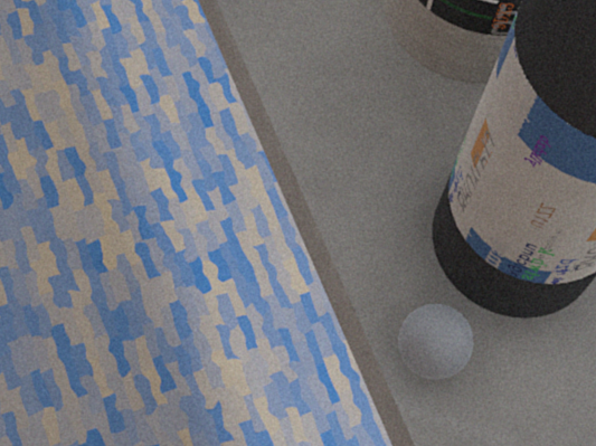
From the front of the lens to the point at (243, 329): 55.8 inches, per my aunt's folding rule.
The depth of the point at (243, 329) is 55.8 inches.
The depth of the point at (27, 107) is 60.5 inches.
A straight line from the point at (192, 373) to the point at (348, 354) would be 7.9 inches long.
